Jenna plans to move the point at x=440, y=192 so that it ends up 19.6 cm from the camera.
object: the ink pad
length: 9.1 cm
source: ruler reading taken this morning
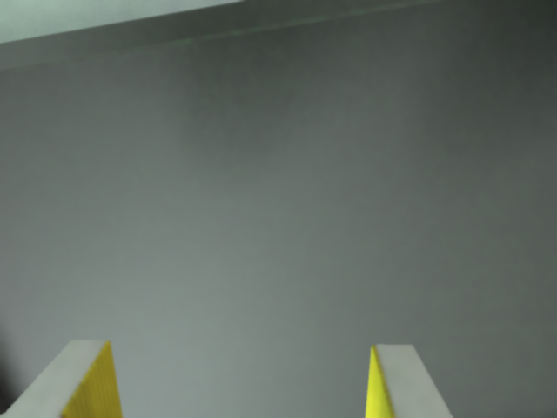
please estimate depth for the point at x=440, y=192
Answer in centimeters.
14.3

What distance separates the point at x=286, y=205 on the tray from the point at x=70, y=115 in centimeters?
7.5

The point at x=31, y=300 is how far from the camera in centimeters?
16.3

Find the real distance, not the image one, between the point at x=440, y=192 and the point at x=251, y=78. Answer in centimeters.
7.1

